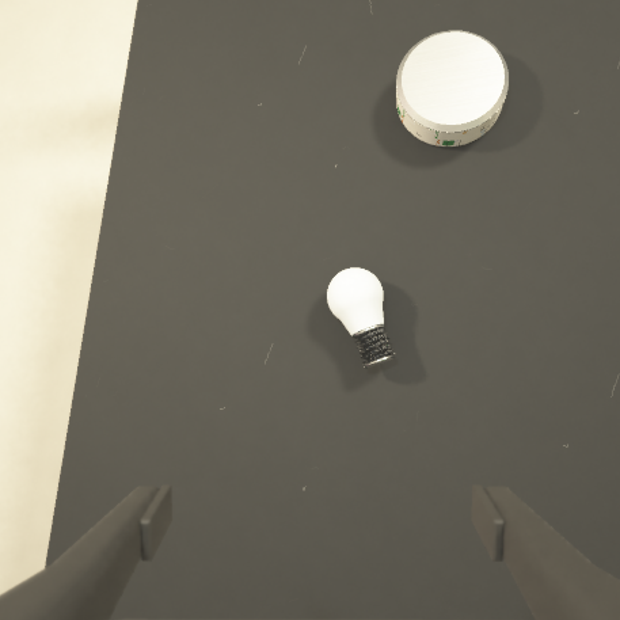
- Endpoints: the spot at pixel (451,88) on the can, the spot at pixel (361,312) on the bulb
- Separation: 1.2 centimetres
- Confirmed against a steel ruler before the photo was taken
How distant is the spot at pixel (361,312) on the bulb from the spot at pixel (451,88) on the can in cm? About 18.5 centimetres, going by the photo. Is 1.2 centimetres a typo?
